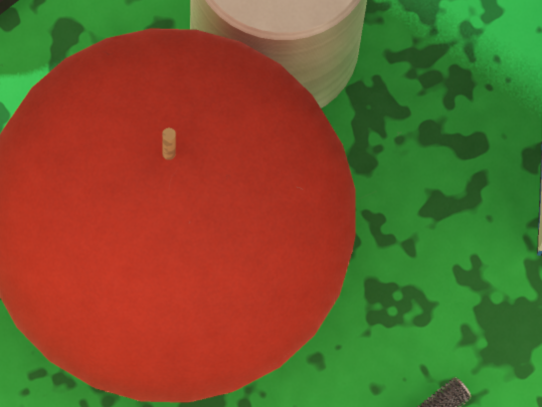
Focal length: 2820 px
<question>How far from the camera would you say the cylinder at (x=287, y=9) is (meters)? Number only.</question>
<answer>0.575</answer>
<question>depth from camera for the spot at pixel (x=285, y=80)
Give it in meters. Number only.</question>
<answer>0.56</answer>
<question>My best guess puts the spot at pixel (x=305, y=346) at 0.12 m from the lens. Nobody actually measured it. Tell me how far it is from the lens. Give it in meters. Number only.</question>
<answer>0.599</answer>
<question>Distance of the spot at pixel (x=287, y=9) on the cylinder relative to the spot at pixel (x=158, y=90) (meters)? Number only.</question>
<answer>0.043</answer>
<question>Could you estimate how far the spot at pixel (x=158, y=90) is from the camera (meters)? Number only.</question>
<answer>0.544</answer>
